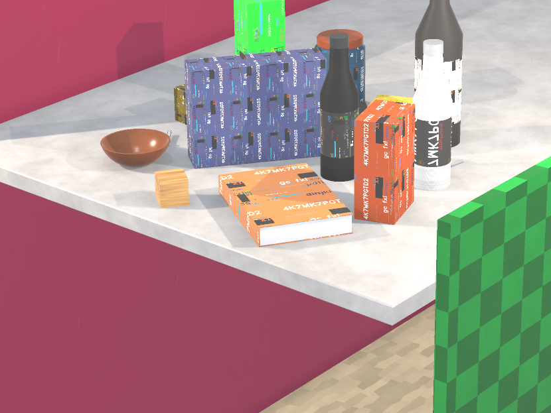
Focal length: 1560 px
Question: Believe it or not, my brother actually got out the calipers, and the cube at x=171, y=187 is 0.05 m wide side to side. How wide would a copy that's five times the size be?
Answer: 0.25 m.

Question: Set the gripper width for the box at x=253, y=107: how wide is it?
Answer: 0.22 m.

